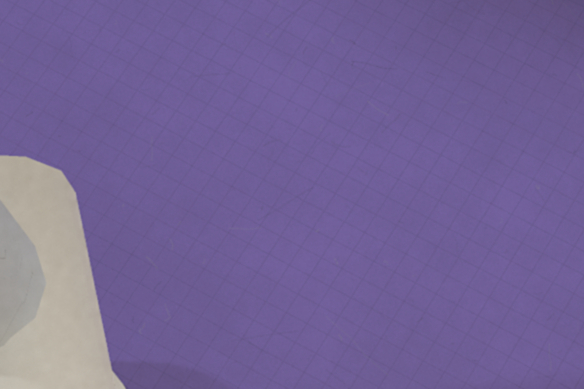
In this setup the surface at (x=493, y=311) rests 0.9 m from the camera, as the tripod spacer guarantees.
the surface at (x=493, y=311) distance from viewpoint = 0.9 m.
